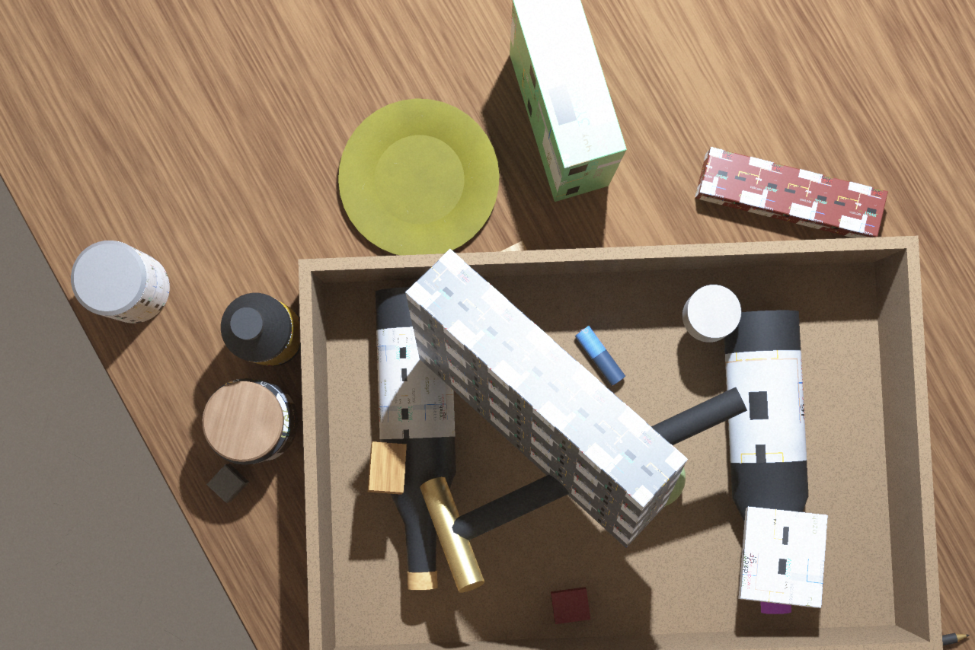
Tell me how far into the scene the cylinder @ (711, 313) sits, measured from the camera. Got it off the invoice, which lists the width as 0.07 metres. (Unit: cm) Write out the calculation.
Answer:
Actual size ≈ 7.0 cm (from the question)
Opposite edges: (690, 334), (732, 292)
Apparent size = √((732 − 690)² + (334 − 292)²) = 59 px
Focal length ≈ 1440 px
Depth = focal length × actual size / apparent size = 1440 × 7.0 / 59 = 170.8 cm
